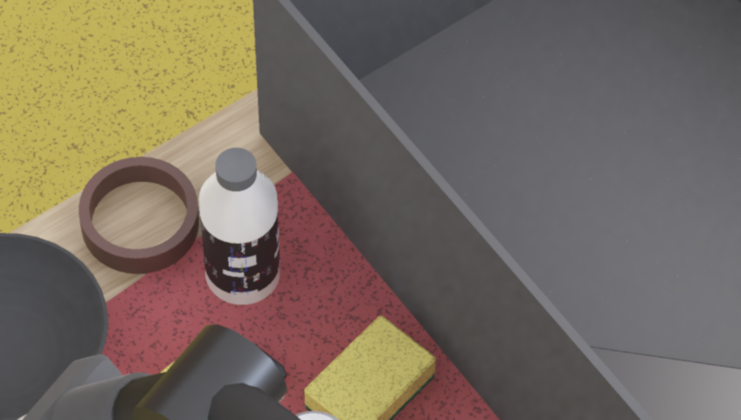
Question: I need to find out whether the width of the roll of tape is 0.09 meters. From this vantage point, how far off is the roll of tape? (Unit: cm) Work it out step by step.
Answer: Physical span ~ 9.3 cm
Edges: (79, 215), (198, 215)
Span in the image = 198 - 79 = 119 px
Focal length ~ 2760 px
Depth = focal length * physical span / span in the image = 2760 * 9.3 / 119 = 215.7 cm
